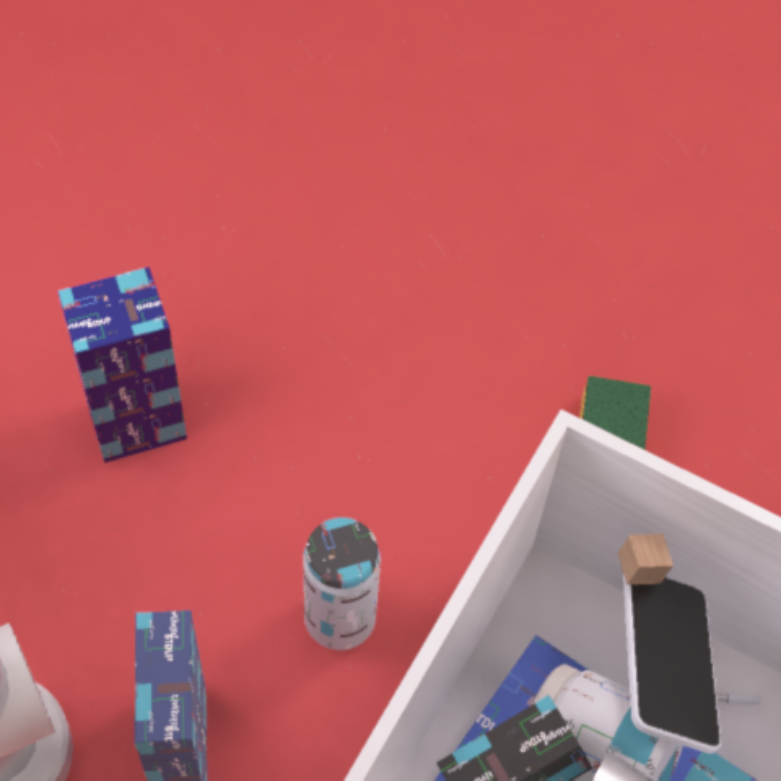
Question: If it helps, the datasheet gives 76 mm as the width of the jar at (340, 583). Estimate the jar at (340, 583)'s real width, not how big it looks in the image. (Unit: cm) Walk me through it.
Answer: Real size ≈ 7.6 cm (as stated)
There's nothing to calculate: the width is 7.6 cm.
